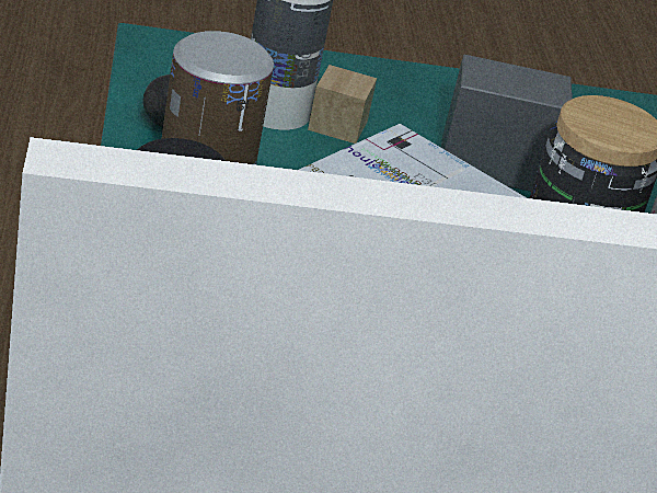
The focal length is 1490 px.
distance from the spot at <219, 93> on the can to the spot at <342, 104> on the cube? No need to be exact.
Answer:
I get 18 centimeters.
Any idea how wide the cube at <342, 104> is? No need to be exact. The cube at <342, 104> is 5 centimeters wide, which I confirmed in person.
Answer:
No need to estimate: it's 5 centimeters.
